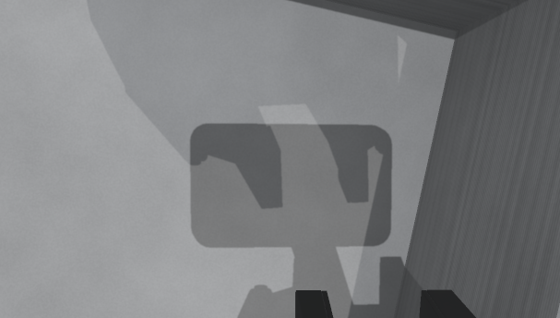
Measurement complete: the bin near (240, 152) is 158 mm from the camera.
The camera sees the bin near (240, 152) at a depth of 158 mm.
